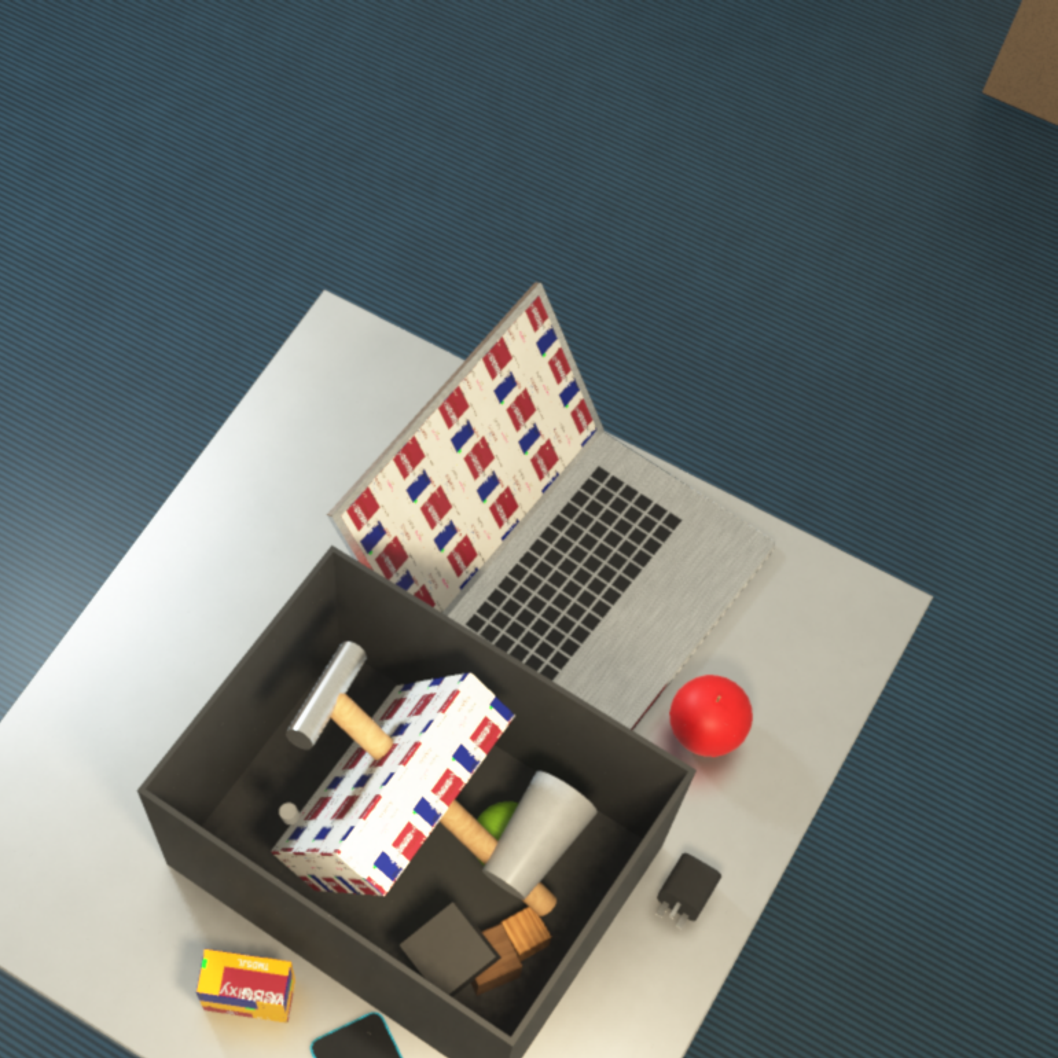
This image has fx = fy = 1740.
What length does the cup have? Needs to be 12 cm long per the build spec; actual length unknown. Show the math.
Depth ≈ 161.7 cm
Edges: (503, 888), (570, 787)
Span in the image = √((570 − 503)² + (888 − 787)²) = 121 px
Actual span = depth × span in the image ÷ focal length = 161.7 × 121 ÷ 1740 = 11.2 cm
